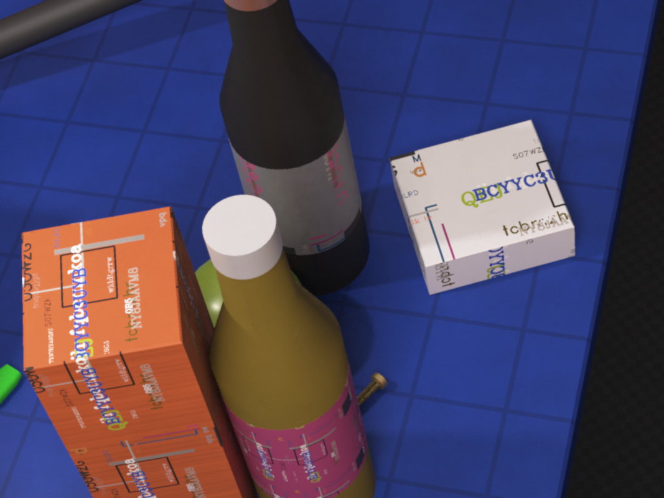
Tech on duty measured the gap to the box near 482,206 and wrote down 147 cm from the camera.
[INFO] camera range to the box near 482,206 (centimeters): 147
